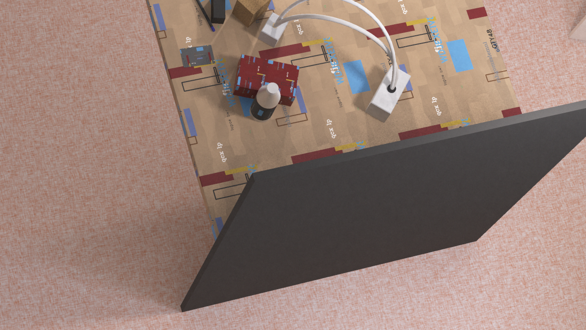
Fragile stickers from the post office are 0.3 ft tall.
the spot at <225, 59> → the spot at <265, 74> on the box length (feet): 0.4
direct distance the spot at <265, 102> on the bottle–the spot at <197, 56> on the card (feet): 0.9
